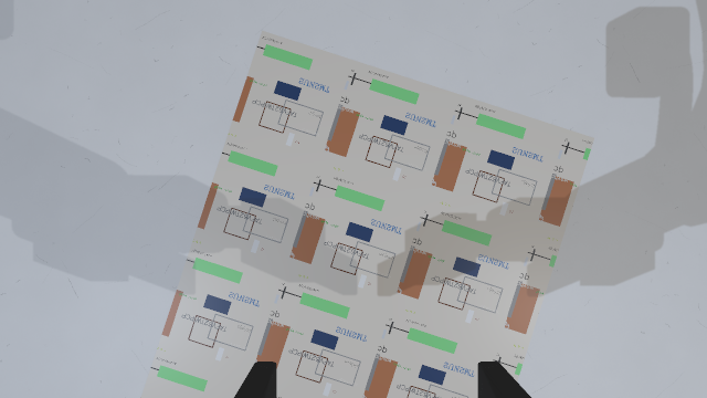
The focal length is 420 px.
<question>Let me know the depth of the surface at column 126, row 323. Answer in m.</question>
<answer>0.251</answer>
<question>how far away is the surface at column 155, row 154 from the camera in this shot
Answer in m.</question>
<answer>0.252</answer>
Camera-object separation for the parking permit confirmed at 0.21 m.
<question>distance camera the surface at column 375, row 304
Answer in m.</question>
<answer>0.251</answer>
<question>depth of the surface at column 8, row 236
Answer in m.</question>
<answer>0.252</answer>
